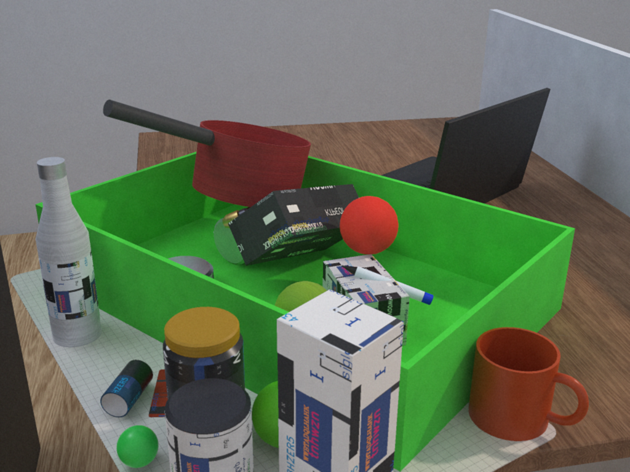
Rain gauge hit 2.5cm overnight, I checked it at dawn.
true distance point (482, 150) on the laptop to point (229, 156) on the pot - 44.5cm
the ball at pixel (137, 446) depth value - 68.6cm
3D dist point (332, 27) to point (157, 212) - 235.9cm
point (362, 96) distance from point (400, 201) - 248.1cm
